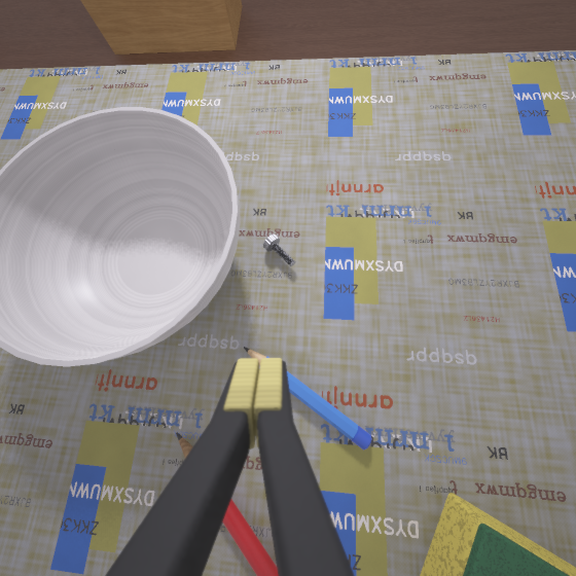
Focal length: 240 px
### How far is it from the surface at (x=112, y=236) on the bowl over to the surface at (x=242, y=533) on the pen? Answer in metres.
about 0.242 m

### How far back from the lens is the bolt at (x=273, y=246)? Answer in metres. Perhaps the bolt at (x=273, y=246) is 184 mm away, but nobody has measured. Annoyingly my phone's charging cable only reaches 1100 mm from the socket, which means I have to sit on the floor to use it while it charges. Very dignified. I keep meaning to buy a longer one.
about 0.194 m

